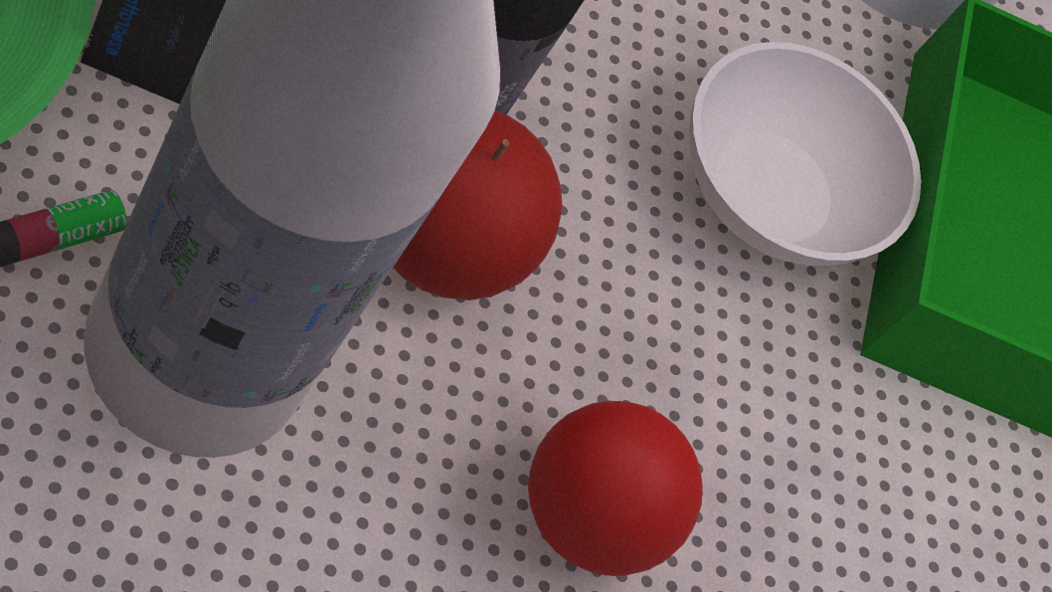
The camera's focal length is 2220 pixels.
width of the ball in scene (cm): 6
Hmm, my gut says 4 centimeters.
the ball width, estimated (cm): 6
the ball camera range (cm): 70
